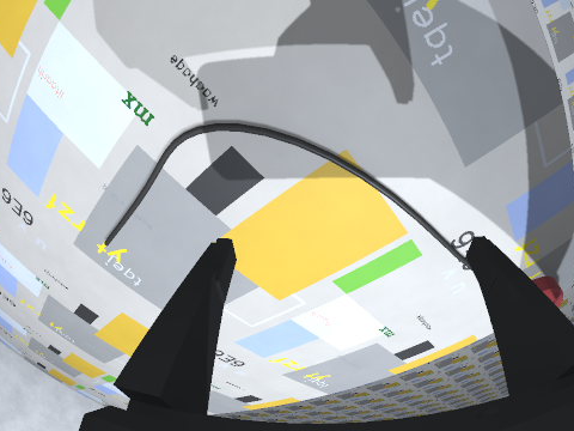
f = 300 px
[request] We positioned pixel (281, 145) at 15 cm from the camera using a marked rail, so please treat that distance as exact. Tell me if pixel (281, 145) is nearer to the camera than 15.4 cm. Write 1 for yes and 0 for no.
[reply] 1
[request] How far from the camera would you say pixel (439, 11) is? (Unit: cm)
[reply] approx. 10.1 cm
